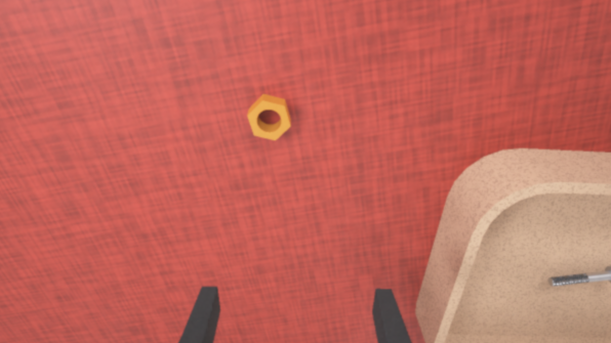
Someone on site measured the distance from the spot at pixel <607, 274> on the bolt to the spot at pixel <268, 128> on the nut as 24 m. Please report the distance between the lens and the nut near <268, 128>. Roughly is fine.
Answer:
20 centimeters
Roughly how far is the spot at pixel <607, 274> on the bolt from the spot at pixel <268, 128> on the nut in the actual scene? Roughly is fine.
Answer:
24 m can't be right. It looks like about 24 centimeters.
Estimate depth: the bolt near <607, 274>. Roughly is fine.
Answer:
26 centimeters
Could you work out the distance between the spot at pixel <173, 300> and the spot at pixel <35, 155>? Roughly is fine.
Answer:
13 centimeters
